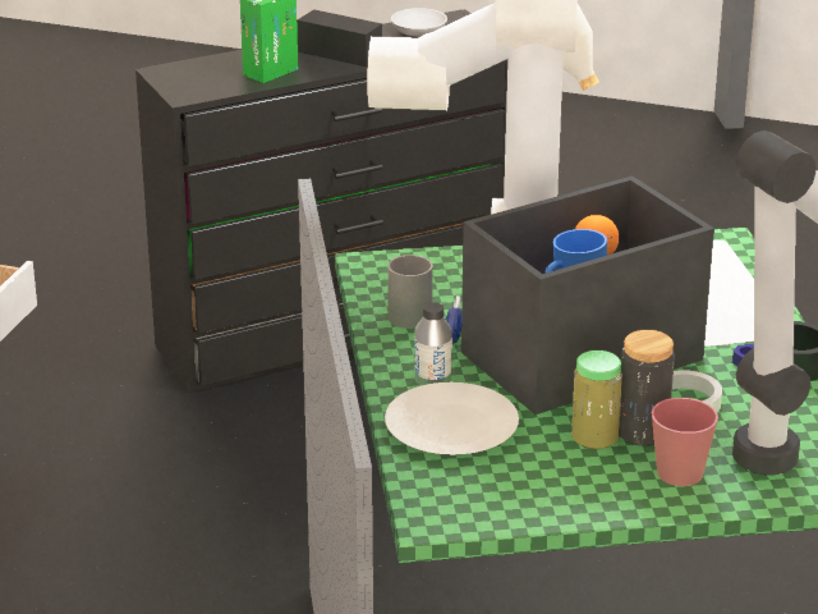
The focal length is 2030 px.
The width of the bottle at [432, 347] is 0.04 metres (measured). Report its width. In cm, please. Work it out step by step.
Actual size = 4.0 cm, as given
No estimate is needed, so the answer is 4.0 cm.
